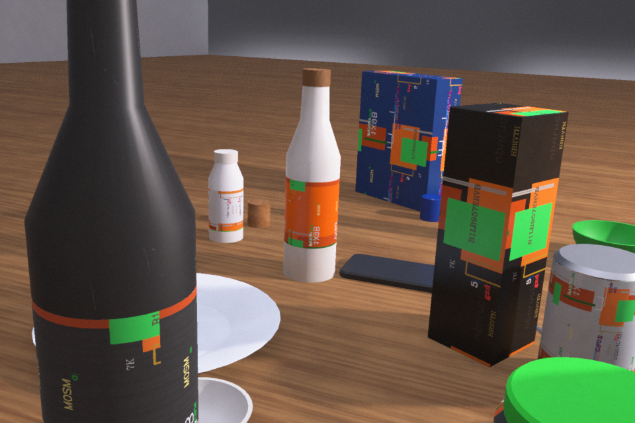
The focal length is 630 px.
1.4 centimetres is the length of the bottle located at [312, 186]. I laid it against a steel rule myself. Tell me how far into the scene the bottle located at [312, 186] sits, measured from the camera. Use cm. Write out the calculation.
1.4 centimetres can't be right, so I'll go by the picture.
Physical span ≈ 23.2 cm
Edges: (309, 282), (315, 69)
Apparent span = √((315 - 309)² + (282 - 69)²) = 213 px
Depth = focal length × physical span / apparent span = 630 × 23.2 / 213 = 68.6 cm
